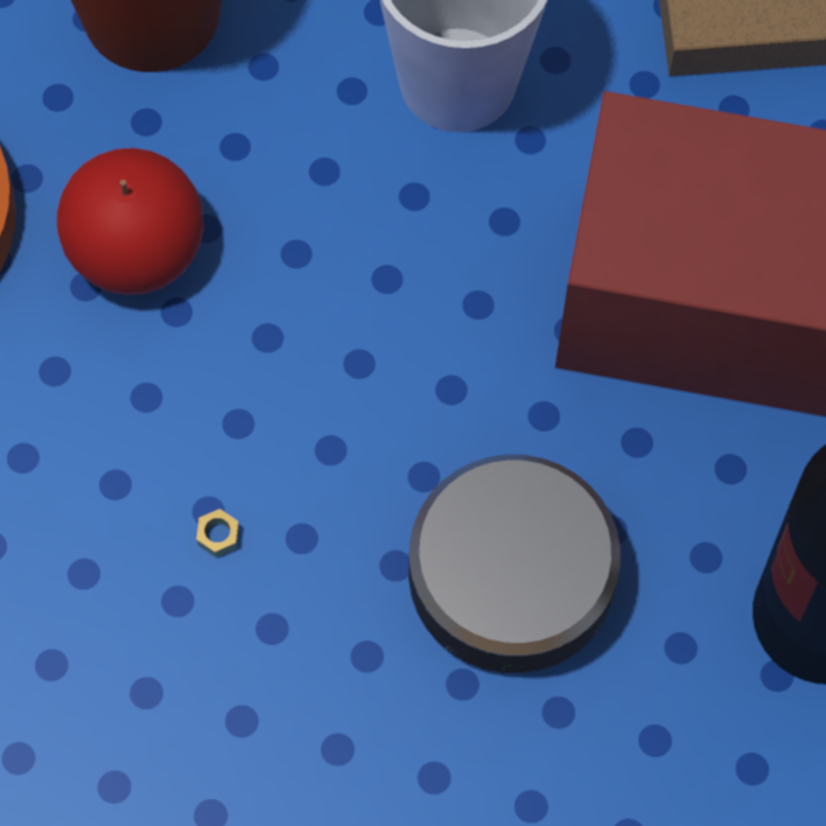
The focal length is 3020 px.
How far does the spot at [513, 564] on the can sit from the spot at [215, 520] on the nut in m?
roughly 0.13 m
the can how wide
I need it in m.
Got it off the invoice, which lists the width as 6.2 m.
That 6.2 m doesn't fit this picture. I'd estimate 0.08 m.
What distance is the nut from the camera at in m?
roughly 1.24 m
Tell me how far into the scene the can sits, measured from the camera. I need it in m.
roughly 1.21 m
